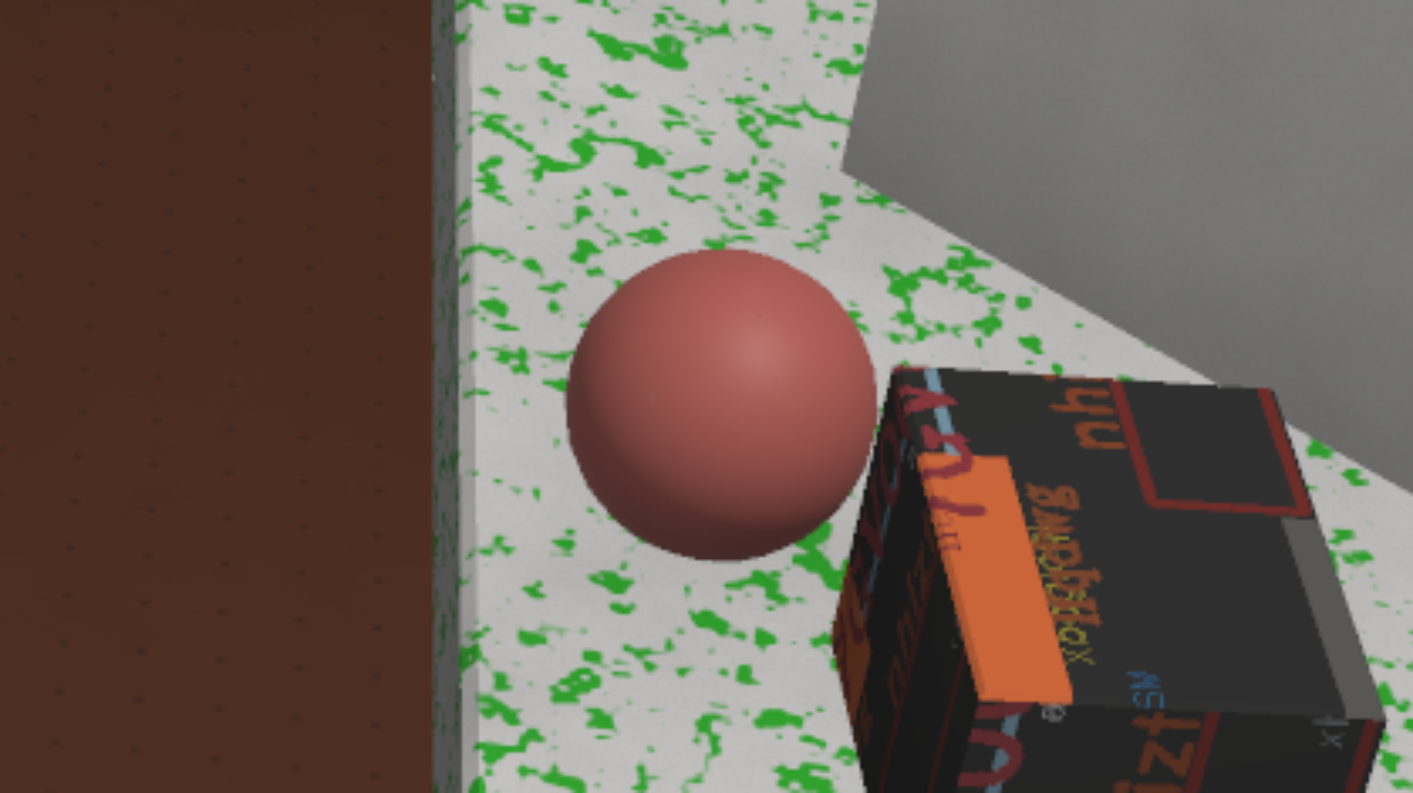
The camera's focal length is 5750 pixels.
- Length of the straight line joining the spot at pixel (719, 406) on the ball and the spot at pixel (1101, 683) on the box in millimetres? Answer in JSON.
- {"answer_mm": 82}
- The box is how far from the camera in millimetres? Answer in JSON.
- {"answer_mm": 710}
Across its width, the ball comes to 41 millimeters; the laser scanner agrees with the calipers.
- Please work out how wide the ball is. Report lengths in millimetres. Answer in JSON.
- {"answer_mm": 41}
